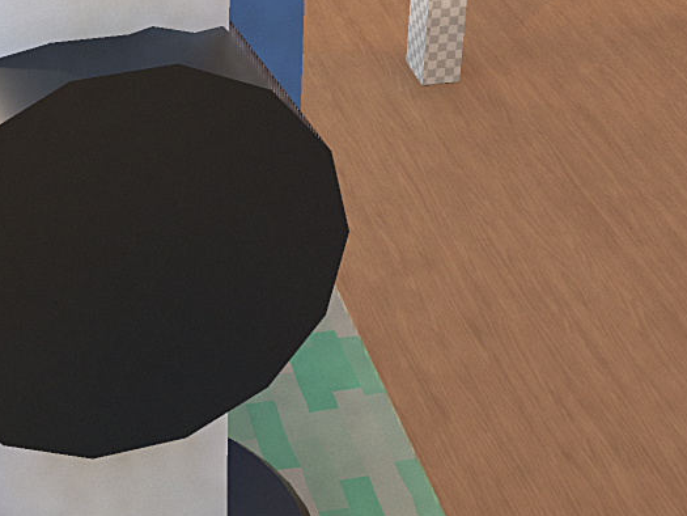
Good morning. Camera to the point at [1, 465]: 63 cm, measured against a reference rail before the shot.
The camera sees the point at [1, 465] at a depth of 63 cm.
